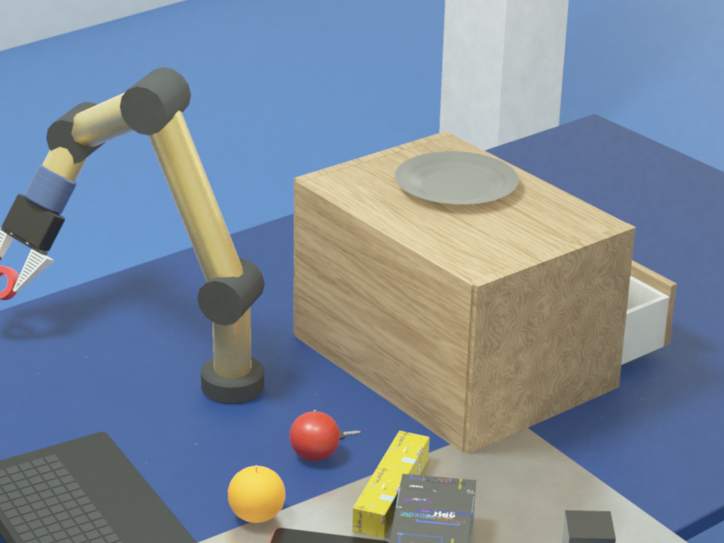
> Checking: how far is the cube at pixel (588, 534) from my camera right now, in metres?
2.29 metres
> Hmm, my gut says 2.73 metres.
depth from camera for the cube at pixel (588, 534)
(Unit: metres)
2.29 metres
